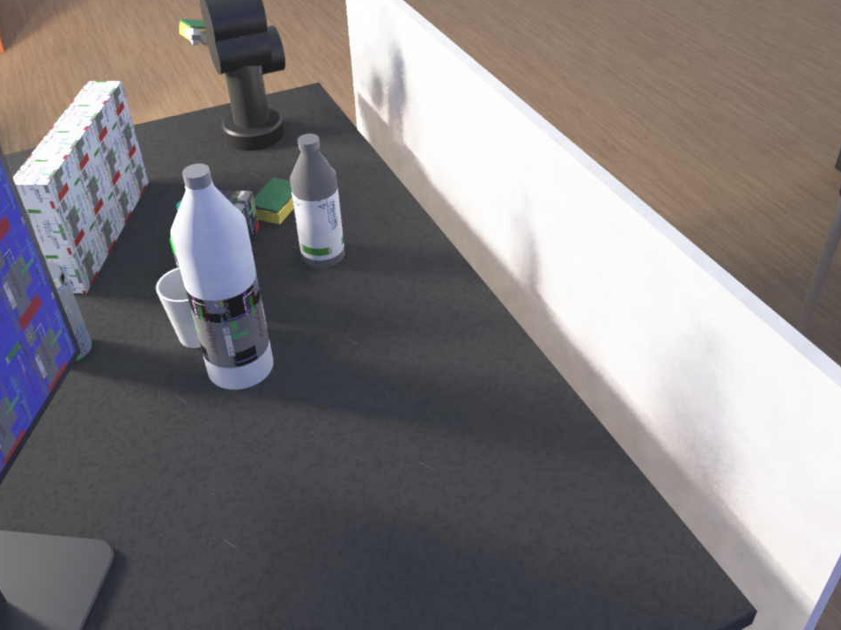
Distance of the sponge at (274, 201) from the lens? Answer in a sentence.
The distance from the camera to the sponge at (274, 201) is 142.6cm.
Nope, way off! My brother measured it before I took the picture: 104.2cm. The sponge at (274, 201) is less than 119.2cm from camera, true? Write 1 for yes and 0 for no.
1
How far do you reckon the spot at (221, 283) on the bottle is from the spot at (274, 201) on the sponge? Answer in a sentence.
The Euclidean distance from the spot at (221, 283) on the bottle to the spot at (274, 201) on the sponge measures 30.7cm.
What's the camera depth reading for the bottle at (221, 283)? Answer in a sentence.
The bottle at (221, 283) has a depth from the camera of 75.1cm.
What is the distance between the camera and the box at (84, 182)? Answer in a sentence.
The distance between the lens and the box at (84, 182) is 93.9cm.
